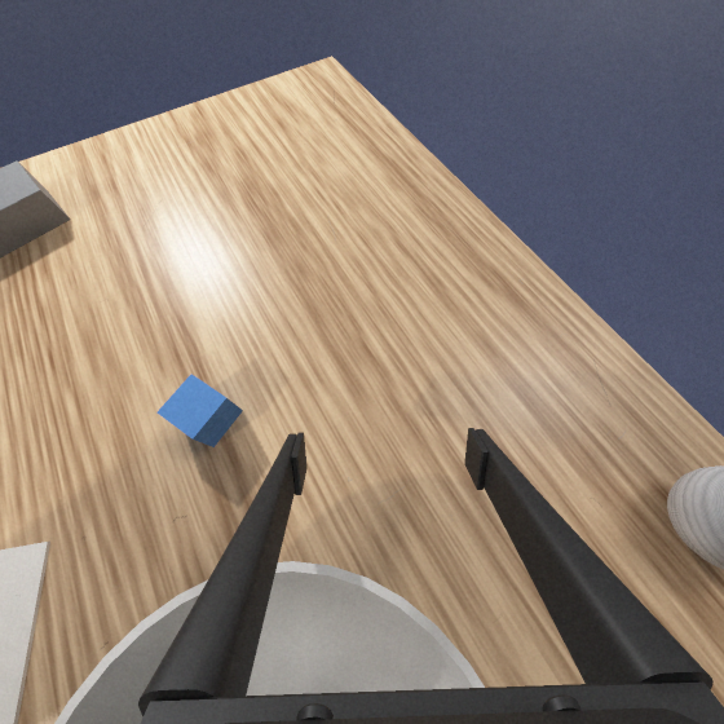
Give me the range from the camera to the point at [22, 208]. 0.219 m
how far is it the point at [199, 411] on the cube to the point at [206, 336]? 0.06 m
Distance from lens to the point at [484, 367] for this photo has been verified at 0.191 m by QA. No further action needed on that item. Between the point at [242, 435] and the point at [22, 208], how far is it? 0.215 m
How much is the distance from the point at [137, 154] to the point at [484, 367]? 0.313 m
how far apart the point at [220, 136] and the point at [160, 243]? 0.117 m
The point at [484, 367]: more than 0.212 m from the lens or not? no
